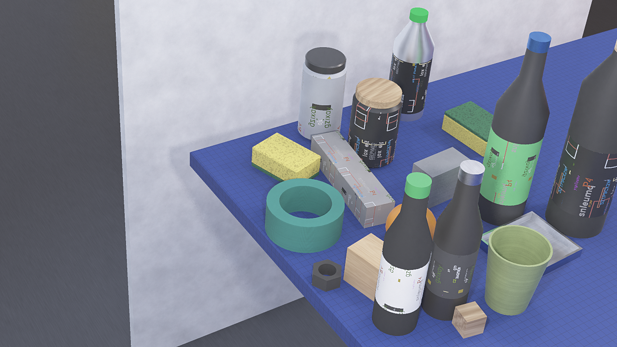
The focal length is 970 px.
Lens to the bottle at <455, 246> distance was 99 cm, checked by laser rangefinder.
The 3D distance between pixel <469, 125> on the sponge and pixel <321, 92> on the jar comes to 21 cm.
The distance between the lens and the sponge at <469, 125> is 131 cm.
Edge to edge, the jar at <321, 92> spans 6 cm.
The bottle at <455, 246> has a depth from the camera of 99 cm.
